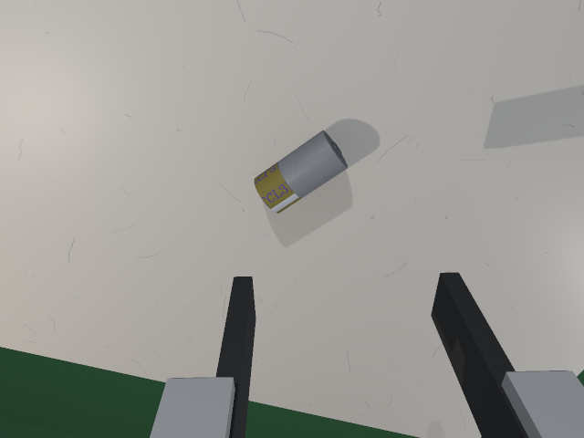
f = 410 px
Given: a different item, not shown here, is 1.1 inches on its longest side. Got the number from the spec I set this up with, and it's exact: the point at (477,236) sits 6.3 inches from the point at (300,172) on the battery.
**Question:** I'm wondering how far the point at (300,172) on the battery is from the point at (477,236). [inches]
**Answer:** 6.3

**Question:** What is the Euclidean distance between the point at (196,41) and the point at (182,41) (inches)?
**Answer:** 0.3

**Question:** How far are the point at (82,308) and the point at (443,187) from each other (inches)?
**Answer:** 12.5

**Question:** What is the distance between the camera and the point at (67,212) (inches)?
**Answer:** 12.1

